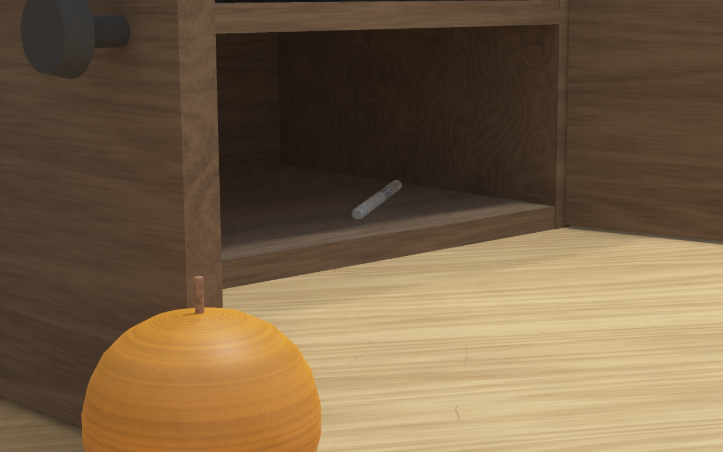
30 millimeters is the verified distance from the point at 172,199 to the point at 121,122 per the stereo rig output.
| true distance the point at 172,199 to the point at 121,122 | 30 millimeters |
